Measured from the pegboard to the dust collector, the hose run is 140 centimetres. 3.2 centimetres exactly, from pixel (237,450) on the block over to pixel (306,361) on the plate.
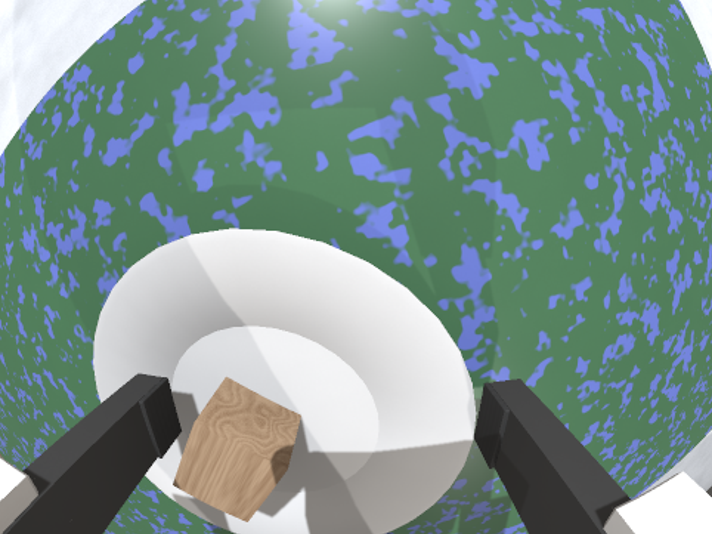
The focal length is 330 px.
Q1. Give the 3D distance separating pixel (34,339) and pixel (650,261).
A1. 26.1 centimetres

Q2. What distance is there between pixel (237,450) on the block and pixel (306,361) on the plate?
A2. 3.2 centimetres

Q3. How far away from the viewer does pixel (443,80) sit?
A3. 7.6 centimetres

